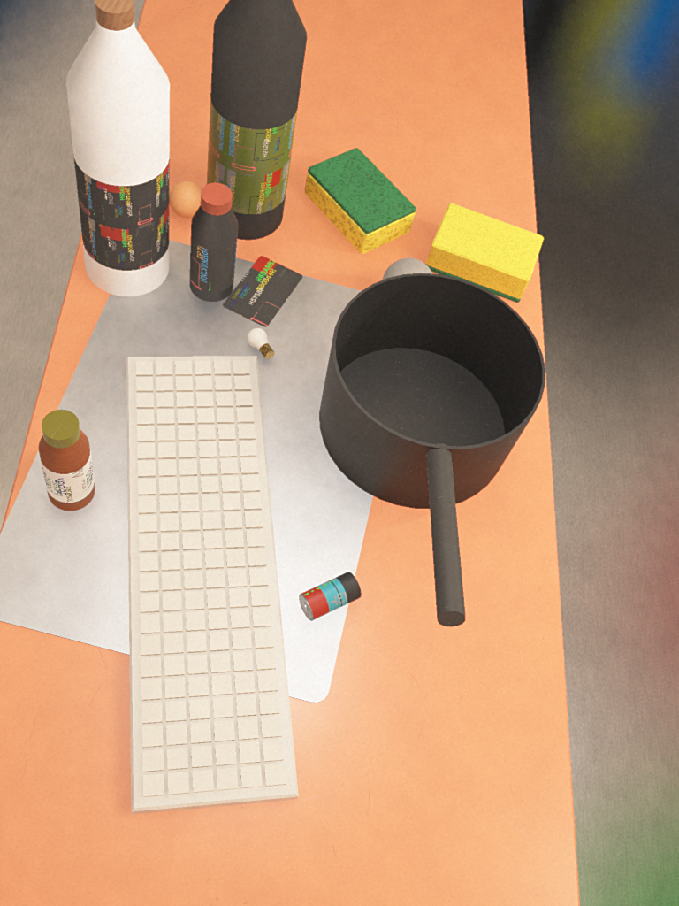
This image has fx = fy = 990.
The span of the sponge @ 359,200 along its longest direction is 0.12m.
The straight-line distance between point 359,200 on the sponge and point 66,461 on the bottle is 0.47m.
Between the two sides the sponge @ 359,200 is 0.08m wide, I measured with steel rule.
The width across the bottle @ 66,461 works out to 0.04m.
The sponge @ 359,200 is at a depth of 1.09m.
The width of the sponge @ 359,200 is 0.08m.
